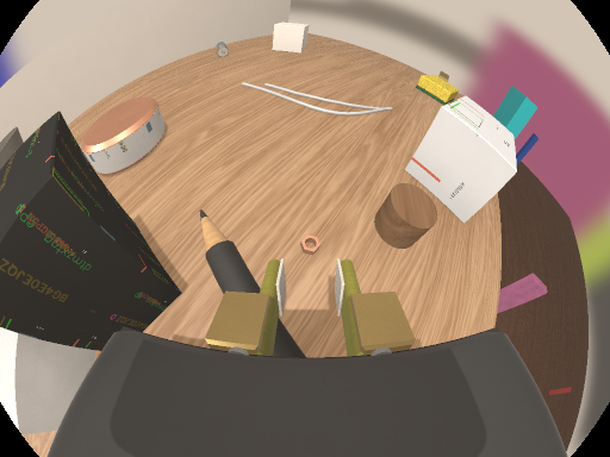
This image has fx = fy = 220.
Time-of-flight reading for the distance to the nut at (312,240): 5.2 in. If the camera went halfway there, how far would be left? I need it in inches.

2.6 in

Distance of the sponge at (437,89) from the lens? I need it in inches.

about 12.3 in

